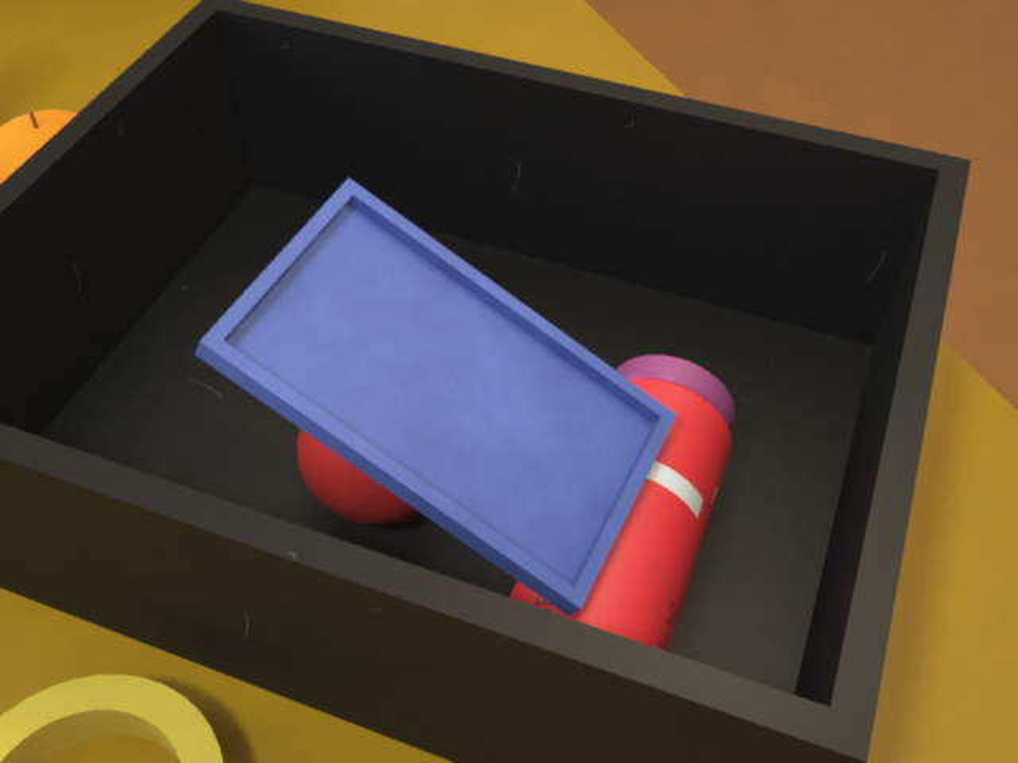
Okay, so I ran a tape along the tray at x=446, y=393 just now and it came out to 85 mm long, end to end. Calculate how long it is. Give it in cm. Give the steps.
Physical span ≈ 8.5 cm (your figure)
There's nothing to calculate: the length is 8.5 cm.
